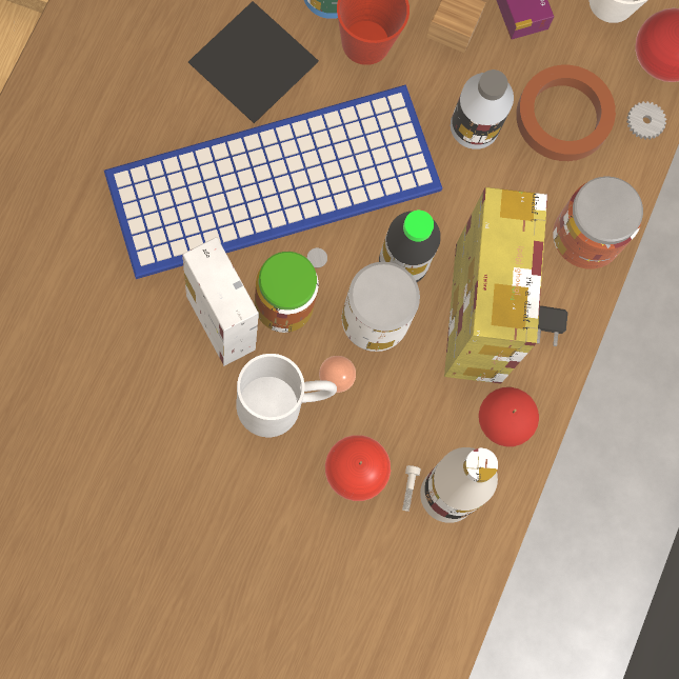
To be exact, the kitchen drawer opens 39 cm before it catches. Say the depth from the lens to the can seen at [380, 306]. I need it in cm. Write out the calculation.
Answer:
Physical span ≈ 7.1 cm
Edges: (348, 290), (410, 321)
Apparent span = sqrt((410 - 348)^2 + (321 - 290)^2) = 69 px
Focal length ≈ 1590 px
Depth = focal length * physical span / apparent span = 1590 * 7.1 / 69 = 163.6 cm
